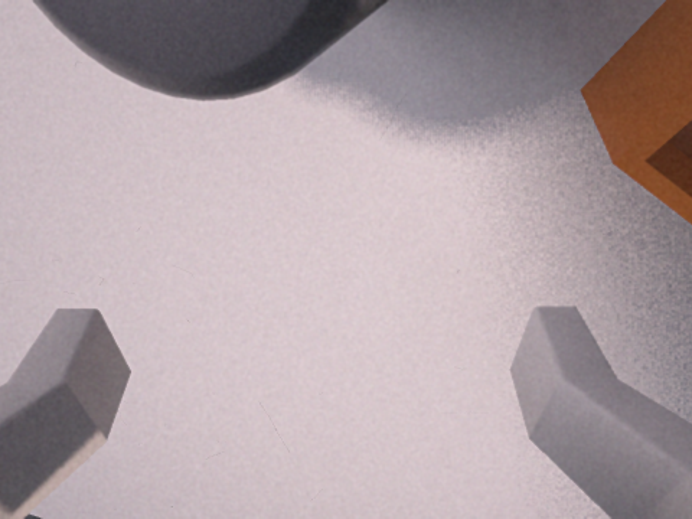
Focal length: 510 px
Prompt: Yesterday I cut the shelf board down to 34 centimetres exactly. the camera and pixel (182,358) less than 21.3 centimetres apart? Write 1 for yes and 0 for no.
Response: 0

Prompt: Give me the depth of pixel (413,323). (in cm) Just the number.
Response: 25.4

